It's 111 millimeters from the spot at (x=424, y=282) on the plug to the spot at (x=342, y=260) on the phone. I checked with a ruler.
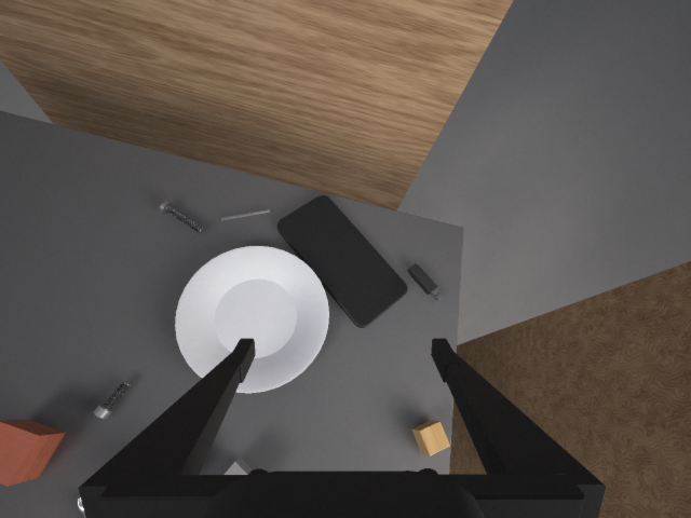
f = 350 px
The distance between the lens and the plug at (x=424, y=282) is 456 millimeters.
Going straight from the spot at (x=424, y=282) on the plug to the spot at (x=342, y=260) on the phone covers 111 millimeters.
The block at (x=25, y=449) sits 304 millimeters from the camera.
